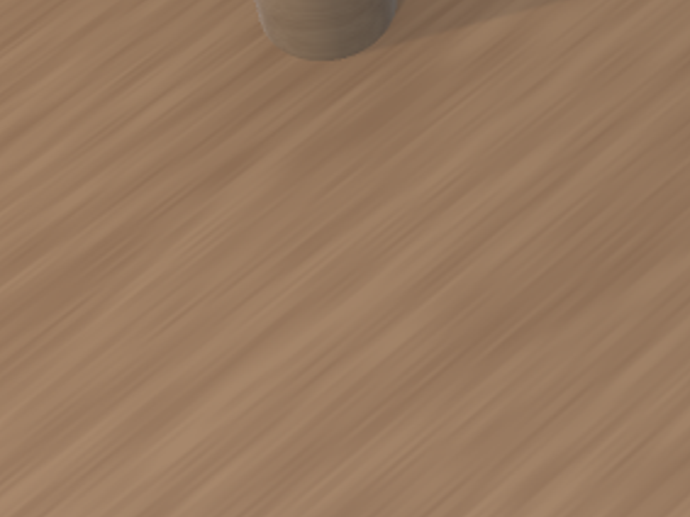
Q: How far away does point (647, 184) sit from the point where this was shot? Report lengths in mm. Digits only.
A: 250
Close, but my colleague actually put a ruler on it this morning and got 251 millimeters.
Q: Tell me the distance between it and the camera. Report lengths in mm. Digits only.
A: 251
